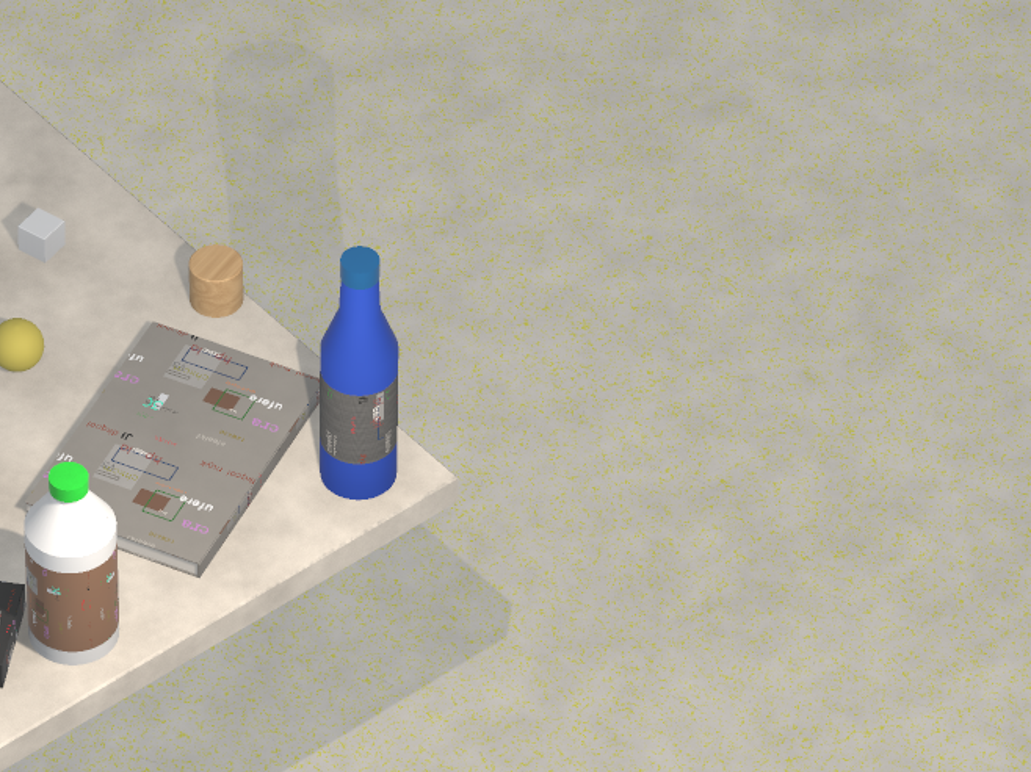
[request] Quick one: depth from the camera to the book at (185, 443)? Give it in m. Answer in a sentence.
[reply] The book at (185, 443) sits about 5.56 metres away.
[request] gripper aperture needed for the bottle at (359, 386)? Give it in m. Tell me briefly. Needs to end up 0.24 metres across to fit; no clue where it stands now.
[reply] About 0.06 metres across.
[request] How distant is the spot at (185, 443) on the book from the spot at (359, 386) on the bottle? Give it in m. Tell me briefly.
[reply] roughly 0.18 metres
